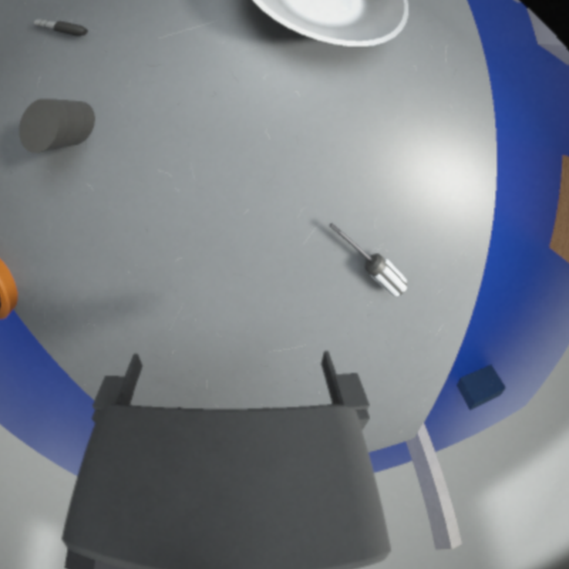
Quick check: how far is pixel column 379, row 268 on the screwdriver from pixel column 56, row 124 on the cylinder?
25.4 centimeters.
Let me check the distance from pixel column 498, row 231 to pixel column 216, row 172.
167.1 centimeters.
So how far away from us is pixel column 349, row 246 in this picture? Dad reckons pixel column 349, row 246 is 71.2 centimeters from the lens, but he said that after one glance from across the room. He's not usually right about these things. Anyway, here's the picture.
21.9 centimeters.
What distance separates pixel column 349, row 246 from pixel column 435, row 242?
9.4 centimeters.
